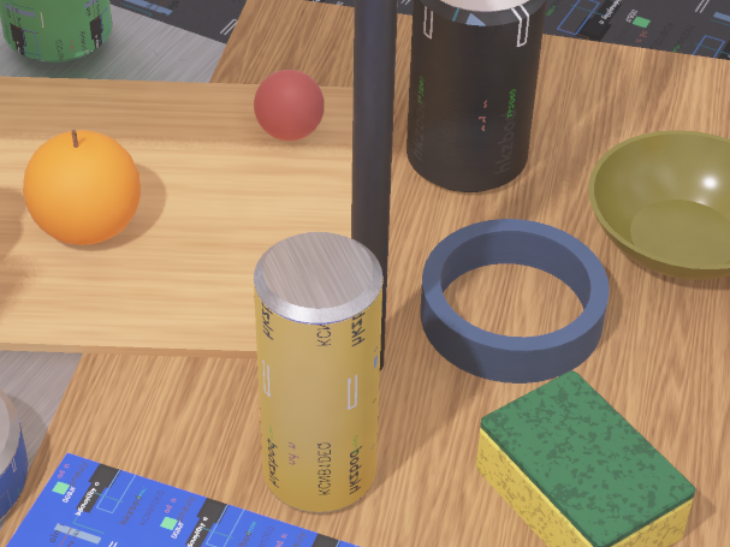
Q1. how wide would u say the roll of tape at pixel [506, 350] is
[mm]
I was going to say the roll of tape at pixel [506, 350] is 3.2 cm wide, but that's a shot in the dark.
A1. I'd say 91 millimetres.

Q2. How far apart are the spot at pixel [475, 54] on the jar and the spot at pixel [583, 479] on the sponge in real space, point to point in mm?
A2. The distance is about 236 millimetres.

